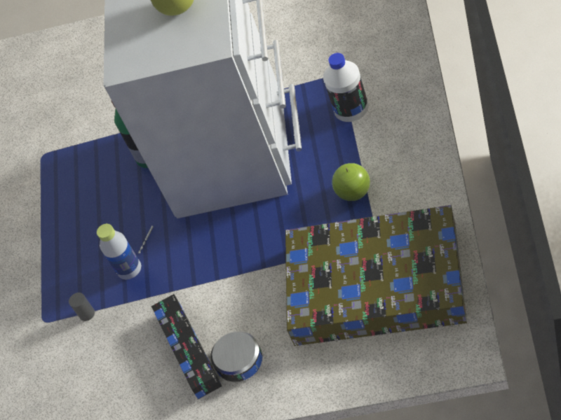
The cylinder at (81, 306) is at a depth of 2.14 m.
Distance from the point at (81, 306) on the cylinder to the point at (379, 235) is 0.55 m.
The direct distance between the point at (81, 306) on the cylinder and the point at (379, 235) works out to 0.55 m.
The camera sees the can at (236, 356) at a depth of 2.01 m.
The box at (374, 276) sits 2.01 m from the camera.
